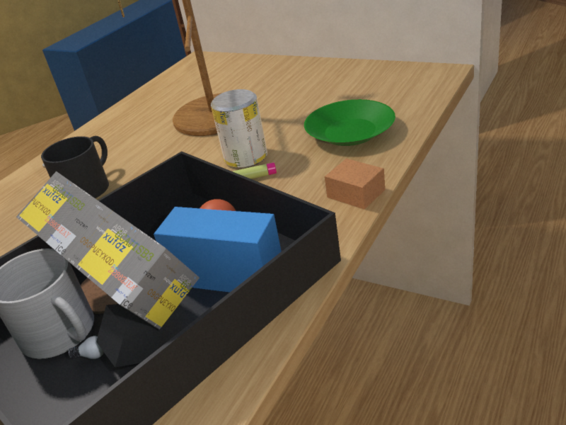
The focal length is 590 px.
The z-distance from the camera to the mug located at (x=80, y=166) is 92.5 centimeters.
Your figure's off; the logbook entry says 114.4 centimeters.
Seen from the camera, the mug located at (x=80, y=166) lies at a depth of 114.4 centimeters.
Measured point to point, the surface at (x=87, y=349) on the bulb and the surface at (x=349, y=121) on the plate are 73.9 centimeters apart.
